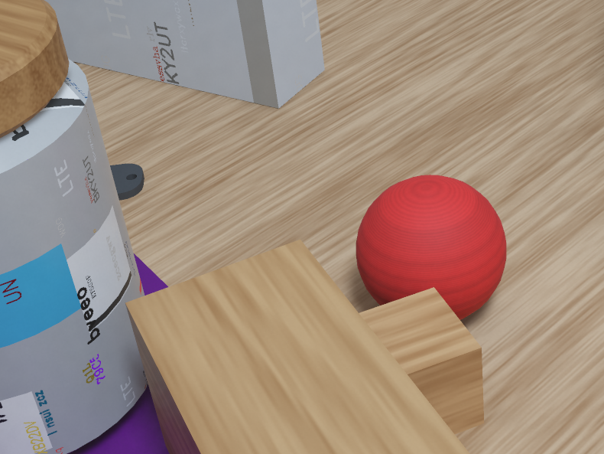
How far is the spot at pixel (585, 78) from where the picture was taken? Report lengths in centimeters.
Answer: 42
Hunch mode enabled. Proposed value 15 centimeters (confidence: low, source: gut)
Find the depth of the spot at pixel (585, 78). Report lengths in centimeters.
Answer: 42
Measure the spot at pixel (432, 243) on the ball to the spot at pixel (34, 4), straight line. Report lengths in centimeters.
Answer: 12
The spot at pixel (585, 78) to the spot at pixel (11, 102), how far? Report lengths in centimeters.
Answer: 25
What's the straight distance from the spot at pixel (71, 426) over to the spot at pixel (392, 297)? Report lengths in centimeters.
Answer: 9
